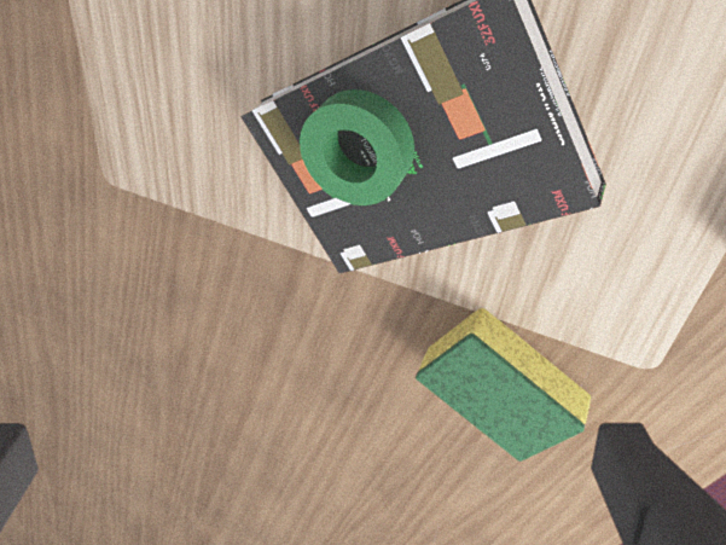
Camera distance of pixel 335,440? Approximately 0.611 m.
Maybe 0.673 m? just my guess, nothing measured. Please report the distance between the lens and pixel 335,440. Approximately 0.611 m.
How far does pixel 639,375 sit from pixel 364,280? Approximately 0.193 m.
